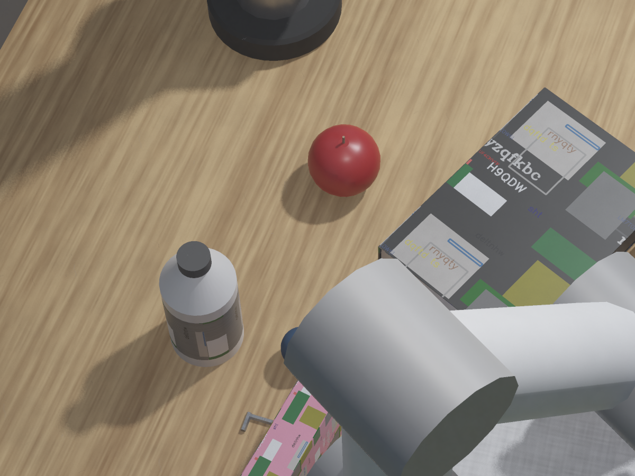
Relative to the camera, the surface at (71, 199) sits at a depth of 70 inches.
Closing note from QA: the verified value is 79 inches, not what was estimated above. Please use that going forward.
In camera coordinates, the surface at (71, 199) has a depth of 79 inches.
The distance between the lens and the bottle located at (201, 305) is 71 inches.
